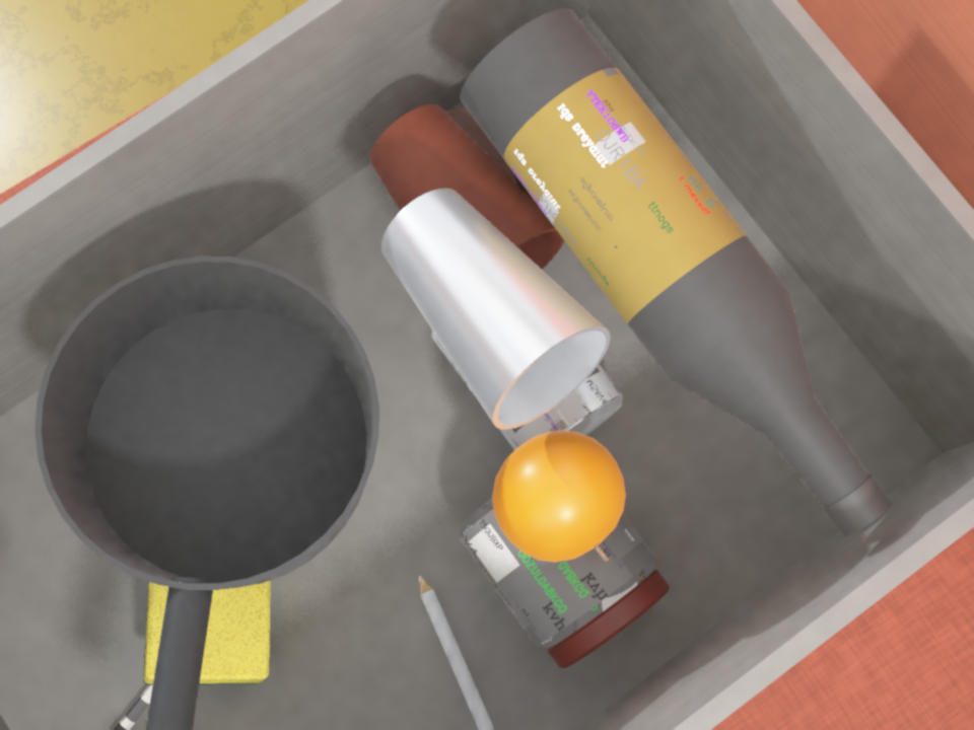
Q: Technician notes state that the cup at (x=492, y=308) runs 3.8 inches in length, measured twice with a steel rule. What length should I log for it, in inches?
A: 3.8 inches.
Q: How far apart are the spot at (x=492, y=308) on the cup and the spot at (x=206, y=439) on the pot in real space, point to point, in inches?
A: 6.1 inches.
